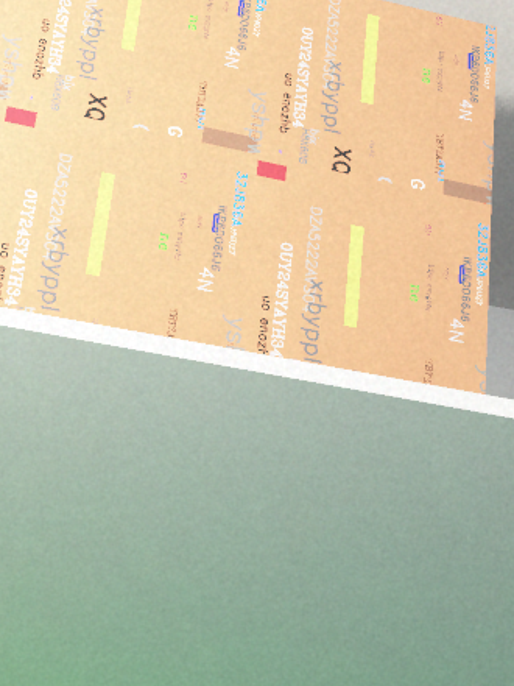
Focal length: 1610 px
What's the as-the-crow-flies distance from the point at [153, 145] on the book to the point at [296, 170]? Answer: 0.052 m
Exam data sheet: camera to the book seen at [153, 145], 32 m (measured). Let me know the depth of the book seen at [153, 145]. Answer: I think there's been a mix-up: it looks like 0.563 m, not 32 m.
